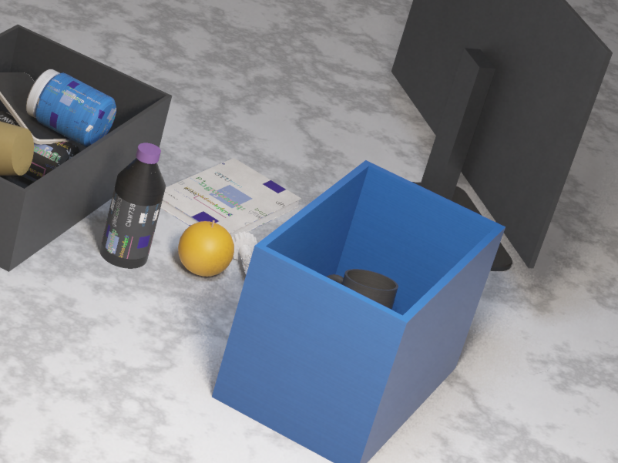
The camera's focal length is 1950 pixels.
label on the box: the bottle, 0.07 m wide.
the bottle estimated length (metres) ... 0.19
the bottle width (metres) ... 0.07
